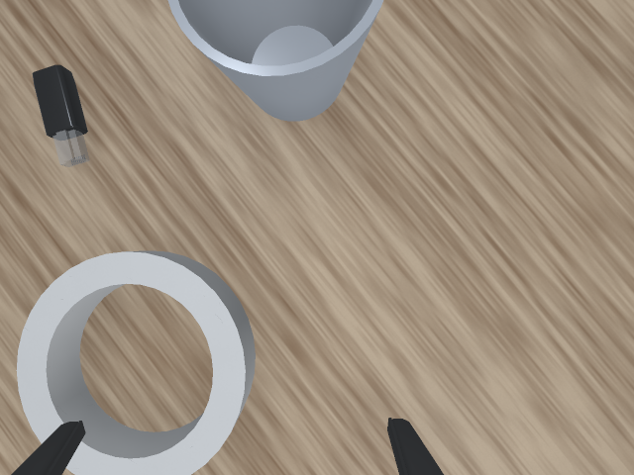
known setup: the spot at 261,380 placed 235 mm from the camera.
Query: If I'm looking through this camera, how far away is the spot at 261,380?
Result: 235 mm.
